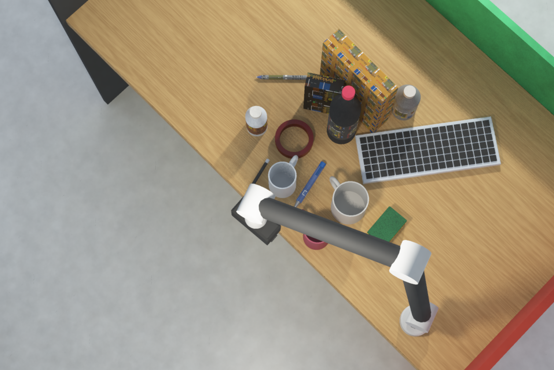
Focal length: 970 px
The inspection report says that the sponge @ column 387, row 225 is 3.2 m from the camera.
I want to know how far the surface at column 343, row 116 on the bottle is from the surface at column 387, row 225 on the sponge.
I get 0.41 m.
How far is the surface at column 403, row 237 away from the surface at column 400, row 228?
It comes to 0.05 m.
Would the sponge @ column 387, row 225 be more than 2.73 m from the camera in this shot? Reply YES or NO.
YES
